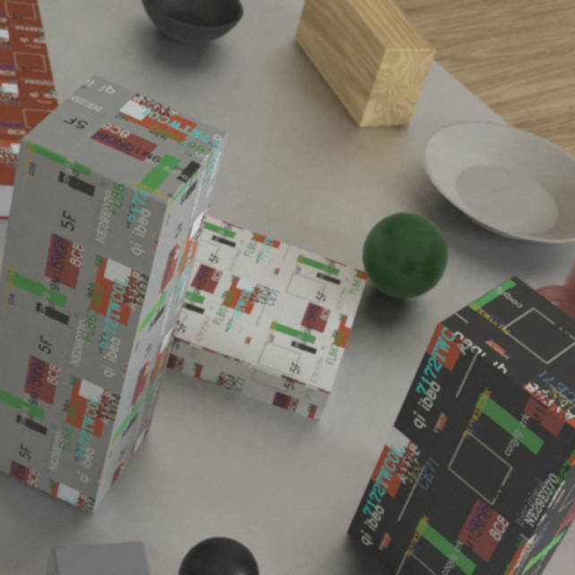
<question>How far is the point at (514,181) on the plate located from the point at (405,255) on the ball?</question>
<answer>21 cm.</answer>
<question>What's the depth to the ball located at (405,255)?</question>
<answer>85 cm.</answer>
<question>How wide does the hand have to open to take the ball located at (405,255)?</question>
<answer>6 cm.</answer>
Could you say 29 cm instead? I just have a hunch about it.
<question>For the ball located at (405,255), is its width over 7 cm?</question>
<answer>No.</answer>
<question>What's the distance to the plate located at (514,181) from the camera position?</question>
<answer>103 cm.</answer>
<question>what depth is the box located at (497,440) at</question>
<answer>62 cm.</answer>
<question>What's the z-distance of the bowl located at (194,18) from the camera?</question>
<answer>108 cm.</answer>
